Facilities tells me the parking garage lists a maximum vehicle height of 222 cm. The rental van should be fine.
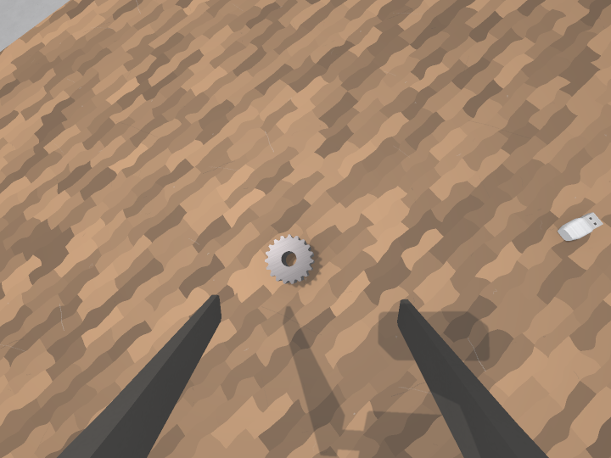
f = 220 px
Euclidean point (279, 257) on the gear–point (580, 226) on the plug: 25.6 cm
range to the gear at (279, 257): 18.8 cm
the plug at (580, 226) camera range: 18.6 cm
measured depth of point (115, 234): 23.1 cm
